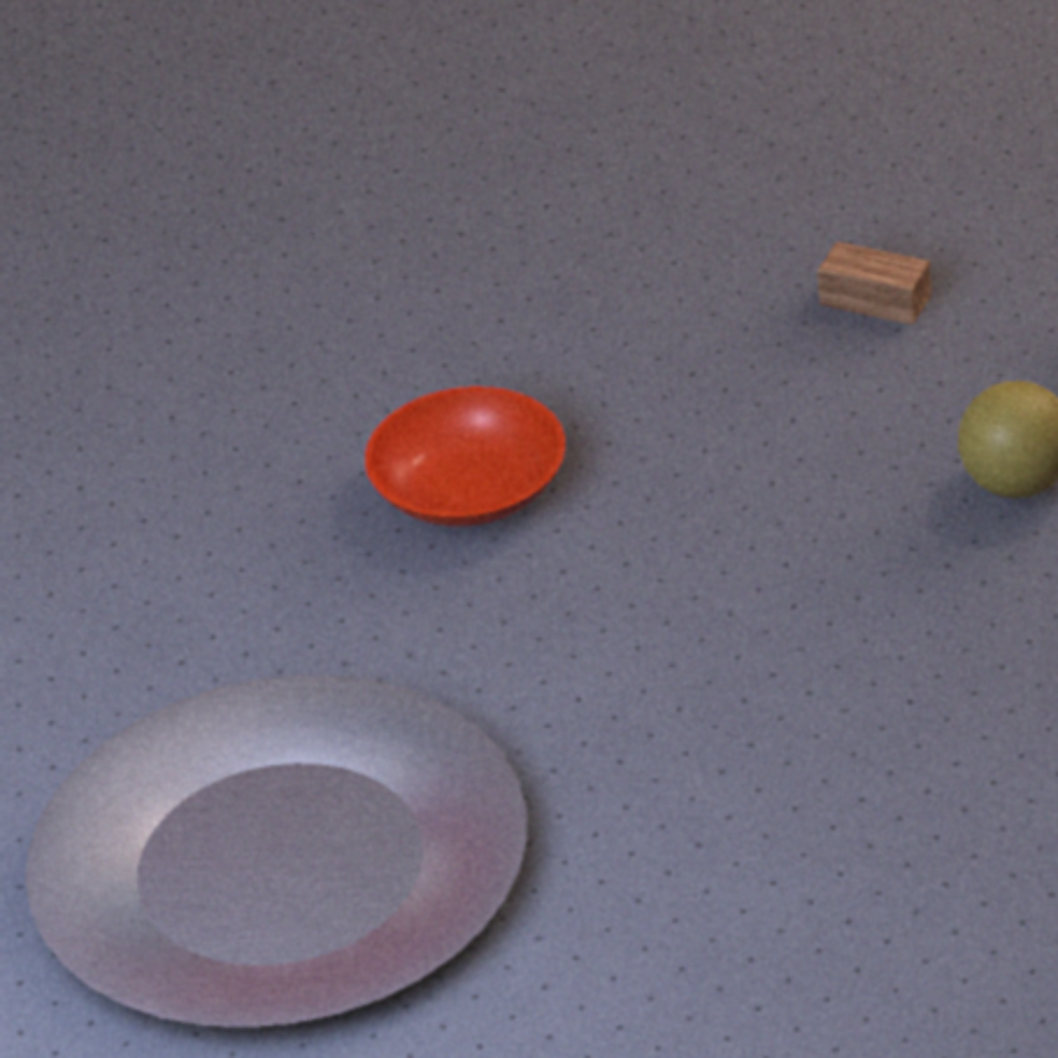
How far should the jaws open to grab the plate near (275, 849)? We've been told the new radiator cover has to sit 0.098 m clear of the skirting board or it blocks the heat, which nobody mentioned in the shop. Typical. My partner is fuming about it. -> 0.23 m
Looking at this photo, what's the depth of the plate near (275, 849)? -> 2.51 m
